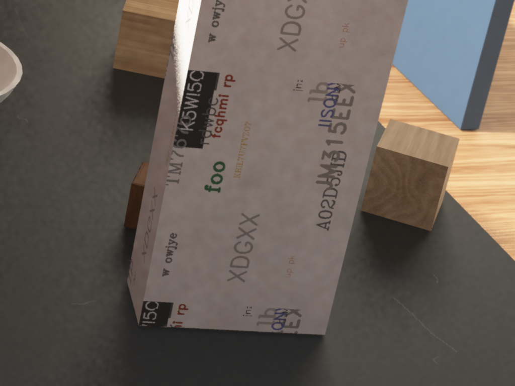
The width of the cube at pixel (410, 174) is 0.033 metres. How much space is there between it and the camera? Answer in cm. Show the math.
True size = 3.3 cm (your figure)
Edges: (372, 163), (446, 185)
Apparent size = √((446 - 372)² + (185 - 163)²) = 77 px
Focal length ≈ 1820 px
Depth = focal length × true size / apparent size = 1820 × 3.3 / 77 = 78.0 cm
